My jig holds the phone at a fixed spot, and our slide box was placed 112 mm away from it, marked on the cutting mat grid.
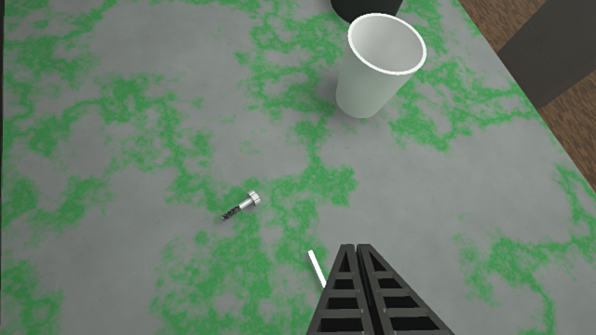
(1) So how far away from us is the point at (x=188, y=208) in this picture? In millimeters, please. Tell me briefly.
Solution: The camera sees the point at (x=188, y=208) at a depth of 294 mm.
